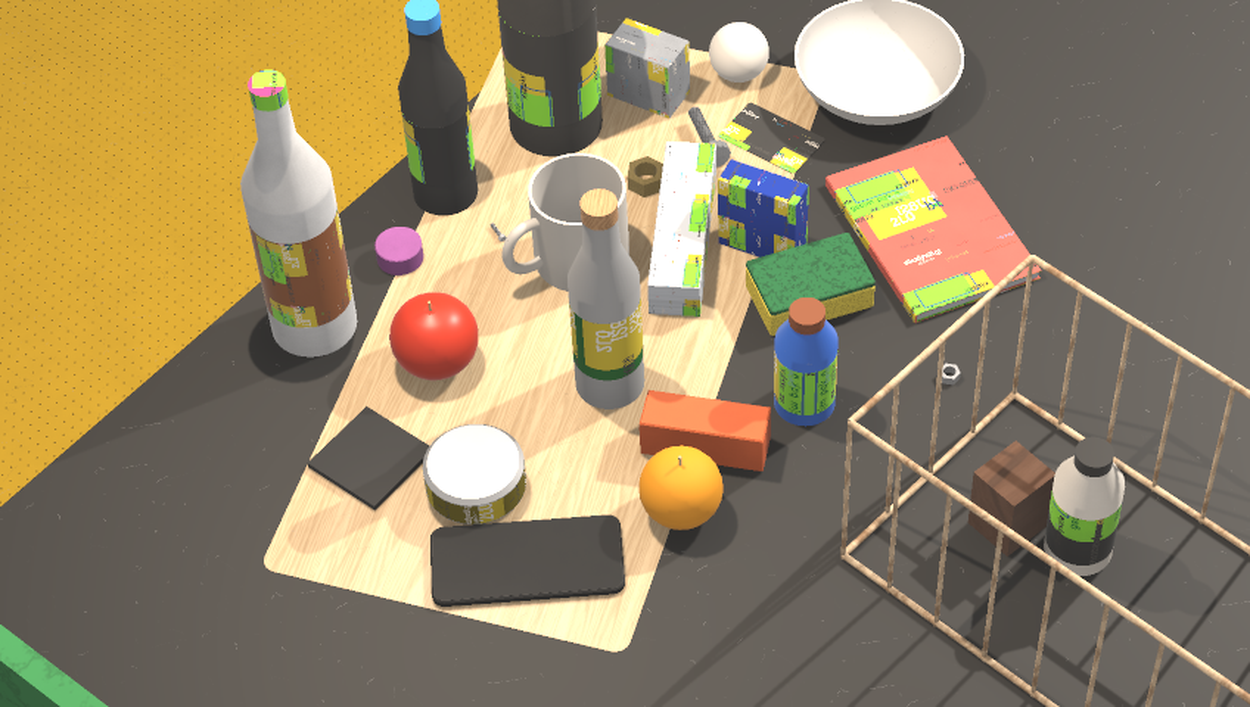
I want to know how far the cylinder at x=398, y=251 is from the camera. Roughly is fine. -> Around 2.3 metres.
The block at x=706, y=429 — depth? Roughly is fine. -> The camera is 2.2 metres from the block at x=706, y=429.
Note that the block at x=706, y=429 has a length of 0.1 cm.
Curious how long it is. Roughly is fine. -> I think there's been a mix-up: it looks like 0.1 metres, not 0.1 cm.
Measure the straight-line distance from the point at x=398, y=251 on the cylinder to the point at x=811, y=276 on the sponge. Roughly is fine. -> About 0.4 metres.
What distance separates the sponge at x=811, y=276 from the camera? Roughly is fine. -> Estimated at 2.3 metres.
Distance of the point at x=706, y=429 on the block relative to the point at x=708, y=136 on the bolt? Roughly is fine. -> My estimate is 0.4 metres.
